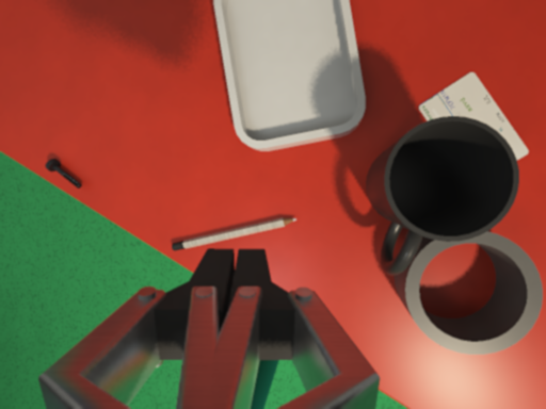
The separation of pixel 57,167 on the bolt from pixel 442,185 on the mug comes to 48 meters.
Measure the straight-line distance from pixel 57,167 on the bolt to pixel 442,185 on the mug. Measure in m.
Roughly 0.387 meters. The 48 meters figure must have the wrong number or unit.
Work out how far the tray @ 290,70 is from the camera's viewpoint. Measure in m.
0.317 meters.
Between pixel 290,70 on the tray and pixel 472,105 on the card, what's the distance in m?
0.166 meters.
